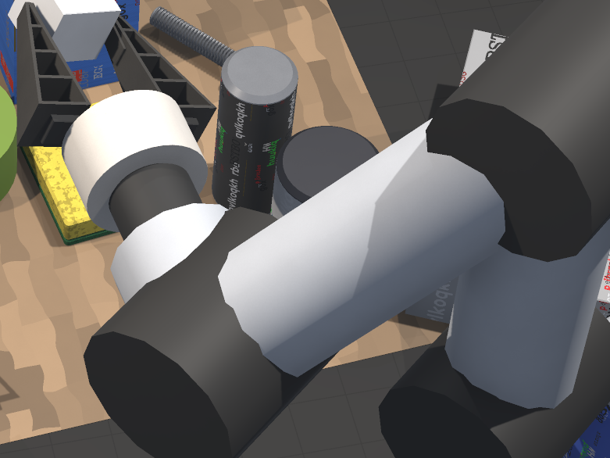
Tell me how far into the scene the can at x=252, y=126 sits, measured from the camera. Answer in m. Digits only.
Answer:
1.91
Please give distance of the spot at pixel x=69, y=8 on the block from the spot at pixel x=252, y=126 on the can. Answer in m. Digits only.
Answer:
0.25
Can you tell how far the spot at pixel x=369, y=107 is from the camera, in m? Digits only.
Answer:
2.07
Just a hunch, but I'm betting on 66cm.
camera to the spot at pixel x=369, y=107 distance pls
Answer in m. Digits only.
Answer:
2.07
